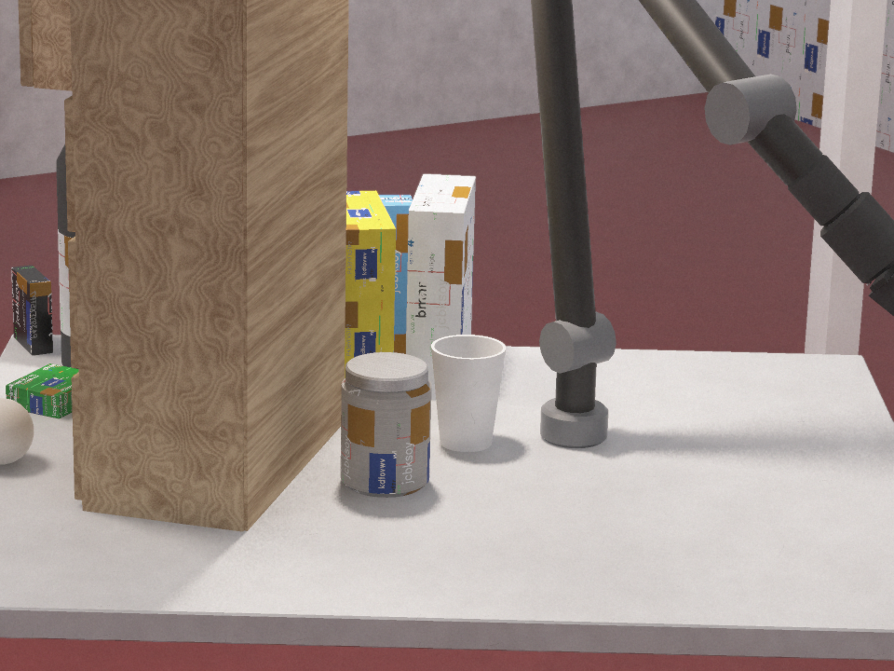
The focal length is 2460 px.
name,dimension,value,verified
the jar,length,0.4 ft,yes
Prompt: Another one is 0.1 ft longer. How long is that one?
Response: 0.5 ft

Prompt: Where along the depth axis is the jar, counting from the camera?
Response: About 6.7 ft

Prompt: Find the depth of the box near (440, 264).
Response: About 7.4 ft

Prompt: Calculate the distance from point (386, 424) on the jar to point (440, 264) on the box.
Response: About 0.8 ft

